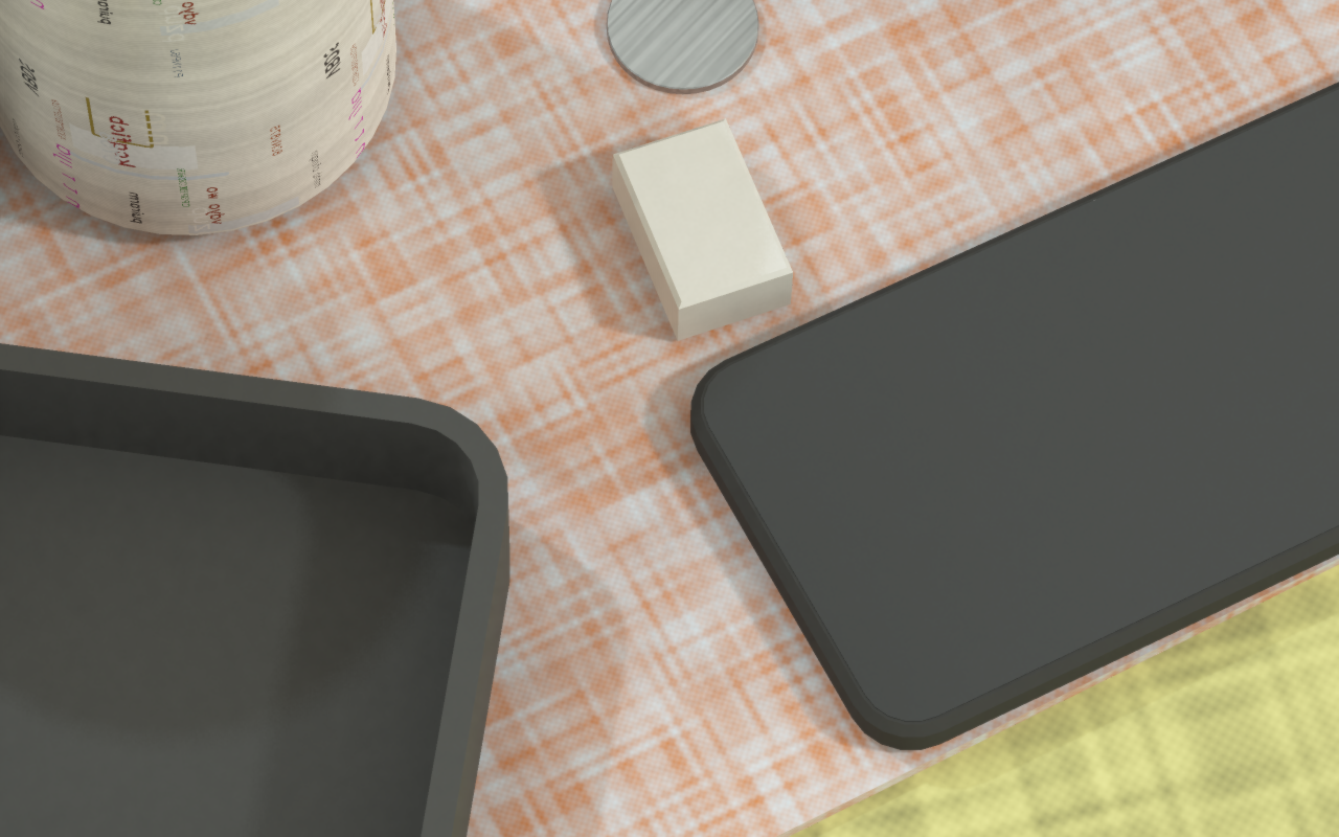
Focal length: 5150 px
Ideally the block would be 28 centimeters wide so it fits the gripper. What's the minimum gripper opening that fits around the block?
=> 2.1 centimeters
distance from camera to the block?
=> 82.3 centimeters
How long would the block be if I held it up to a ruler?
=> 3.2 centimeters
